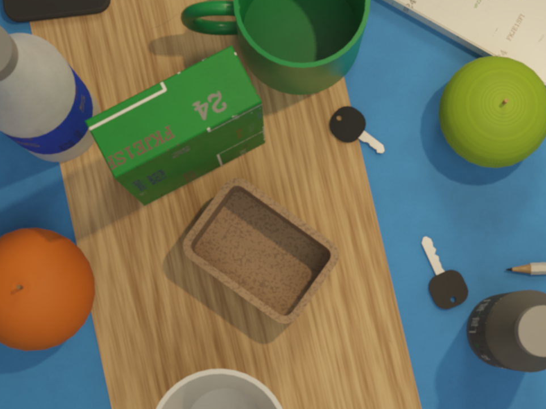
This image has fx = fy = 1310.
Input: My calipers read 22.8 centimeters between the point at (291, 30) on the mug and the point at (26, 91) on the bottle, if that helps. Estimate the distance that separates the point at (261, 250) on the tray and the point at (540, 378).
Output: I get 20.2 centimeters.
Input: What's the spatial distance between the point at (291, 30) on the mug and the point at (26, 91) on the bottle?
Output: 22.8 centimeters, going by the figure you gave.
